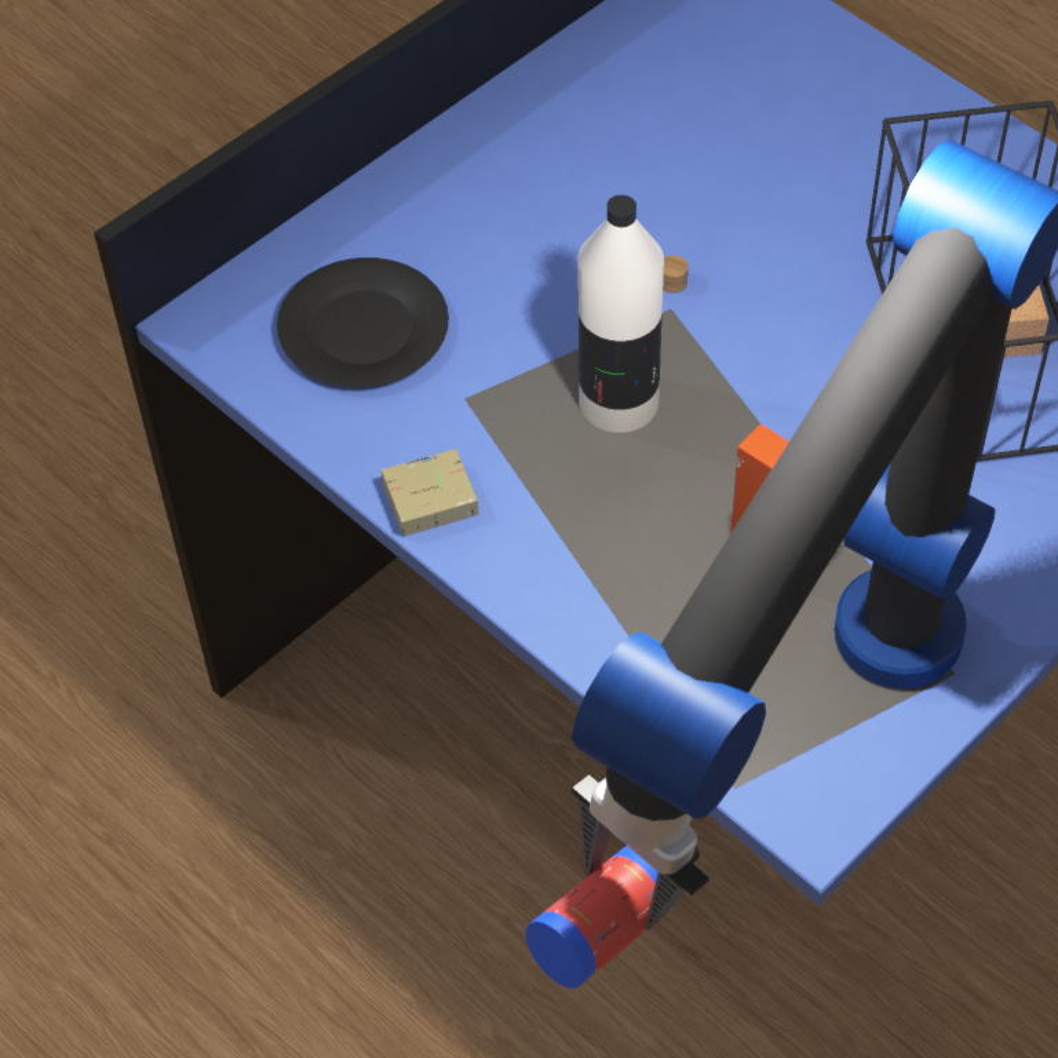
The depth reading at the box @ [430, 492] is 2.43 m.
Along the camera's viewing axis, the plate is 2.59 m out.
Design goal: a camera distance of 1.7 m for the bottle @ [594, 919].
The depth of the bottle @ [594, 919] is 1.86 m.
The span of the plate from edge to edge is 0.19 m.
